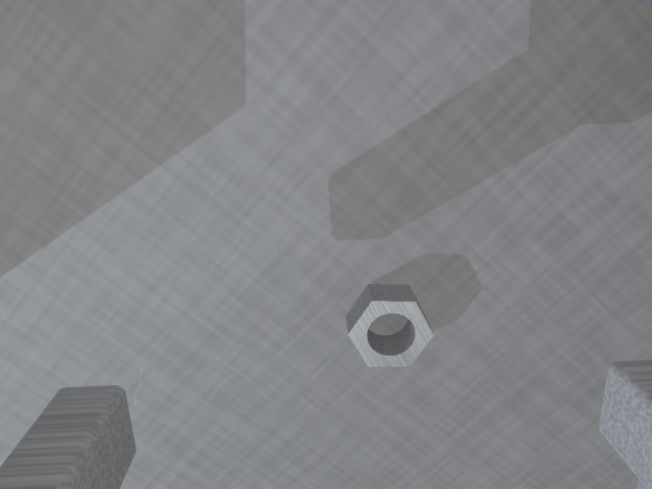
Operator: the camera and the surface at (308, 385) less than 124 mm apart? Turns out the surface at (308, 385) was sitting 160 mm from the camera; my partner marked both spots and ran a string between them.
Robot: No
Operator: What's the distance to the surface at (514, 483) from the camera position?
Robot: 176 mm
